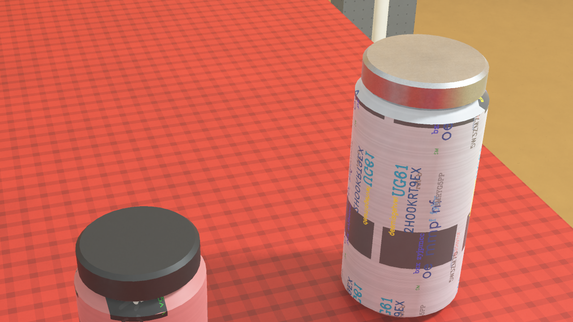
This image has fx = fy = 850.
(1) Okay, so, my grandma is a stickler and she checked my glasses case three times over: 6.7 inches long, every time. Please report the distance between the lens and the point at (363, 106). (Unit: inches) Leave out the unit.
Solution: 16.9
